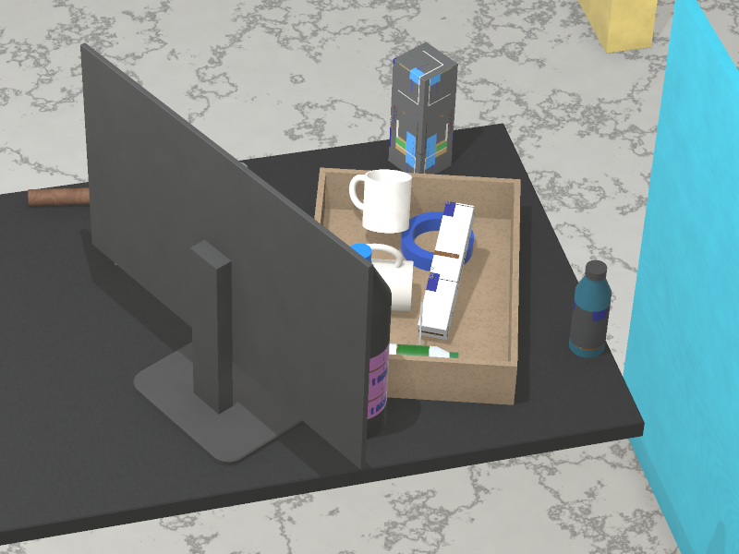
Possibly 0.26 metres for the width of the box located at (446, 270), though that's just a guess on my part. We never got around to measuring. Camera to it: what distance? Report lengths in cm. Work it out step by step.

Physical size ≈ 4.4 cm
Opposite edges: (431, 267), (461, 273)
Size in pixels = √((461 − 431)² + (273 − 267)²) = 31 px
Focal length ≈ 2490 px
Distance = focal length × physical size ÷ size in pixels = 2490 × 4.4 ÷ 31 = 353.4 cm
